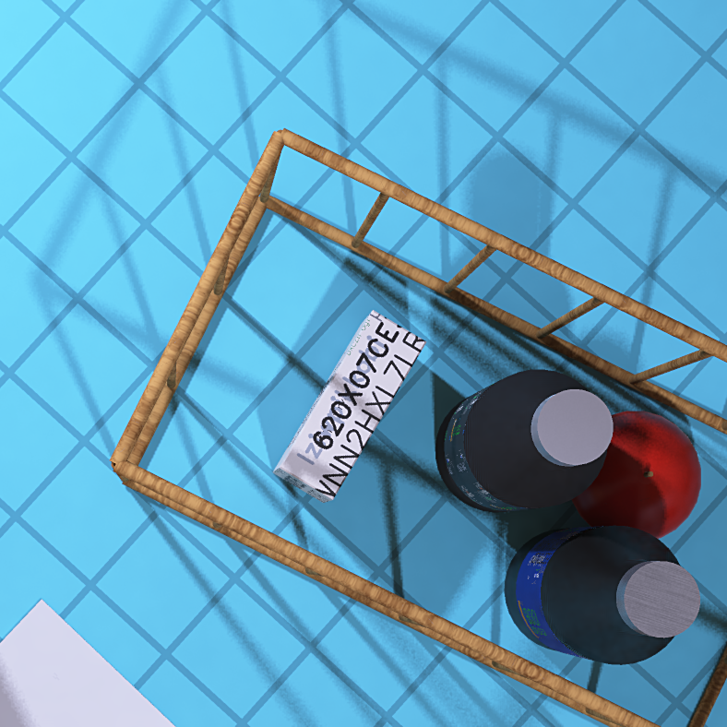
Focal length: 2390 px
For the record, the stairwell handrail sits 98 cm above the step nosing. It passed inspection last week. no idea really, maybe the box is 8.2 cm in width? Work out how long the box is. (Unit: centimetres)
8.9 cm
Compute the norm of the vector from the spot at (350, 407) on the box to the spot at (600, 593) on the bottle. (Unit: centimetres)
16.8 cm
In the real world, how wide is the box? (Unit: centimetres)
3 cm
